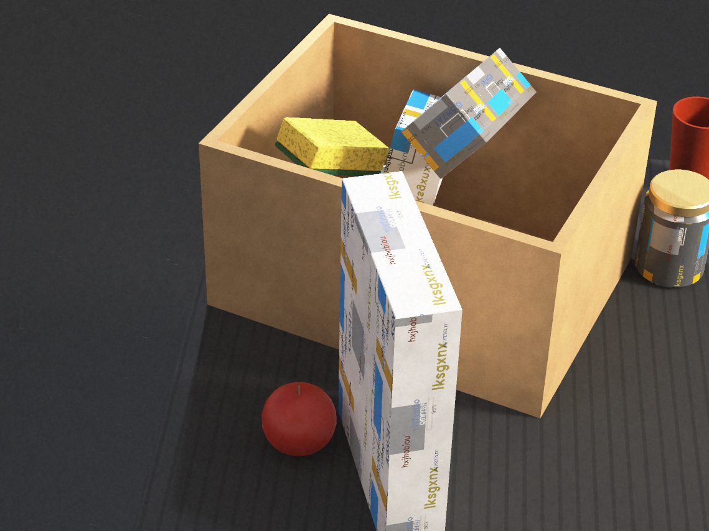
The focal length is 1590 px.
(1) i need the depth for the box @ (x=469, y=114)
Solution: About 1.62 m.
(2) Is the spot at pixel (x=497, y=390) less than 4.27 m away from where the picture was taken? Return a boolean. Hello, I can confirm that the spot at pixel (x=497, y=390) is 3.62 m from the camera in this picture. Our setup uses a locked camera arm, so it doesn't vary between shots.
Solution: True.
